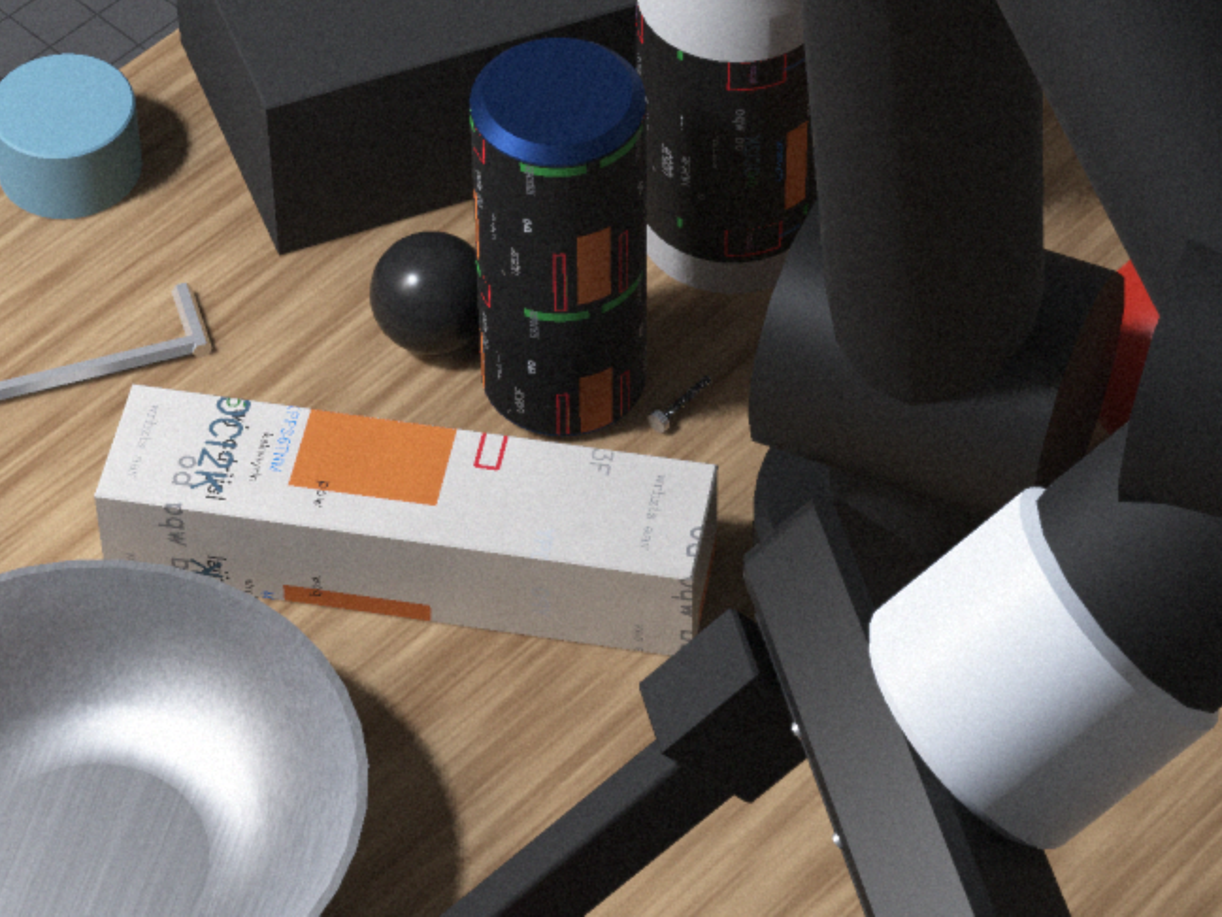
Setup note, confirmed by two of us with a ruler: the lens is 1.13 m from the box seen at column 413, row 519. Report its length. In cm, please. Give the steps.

Distance = 113.0 cm (as stated)
Opposite edges: (103, 476), (712, 562)
Apparent size = √((712 − 103)² + (562 − 476)²) = 615 px
Focal length ≈ 4540 px
Real size = distance × apparent size / focal length = 113.0 × 615 / 4540 = 15.3 cm
